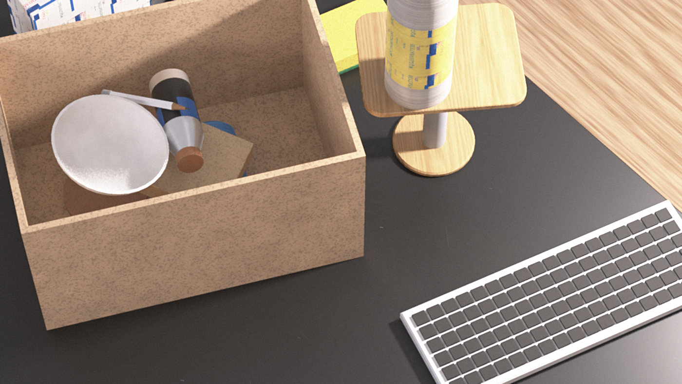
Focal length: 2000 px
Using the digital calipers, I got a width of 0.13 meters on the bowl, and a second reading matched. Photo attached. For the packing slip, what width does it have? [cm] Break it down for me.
Physical size ≈ 13.0 cm (given)
No estimate is needed, so the answer is 13.0 cm.
